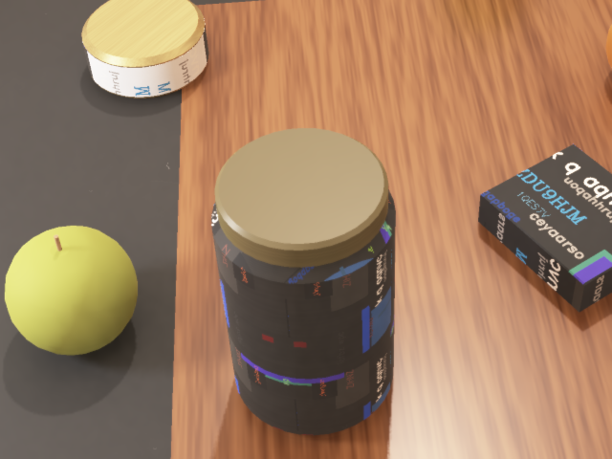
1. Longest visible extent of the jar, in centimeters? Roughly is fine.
16
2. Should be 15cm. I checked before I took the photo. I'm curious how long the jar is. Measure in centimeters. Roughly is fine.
15
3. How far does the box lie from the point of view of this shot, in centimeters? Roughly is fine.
62
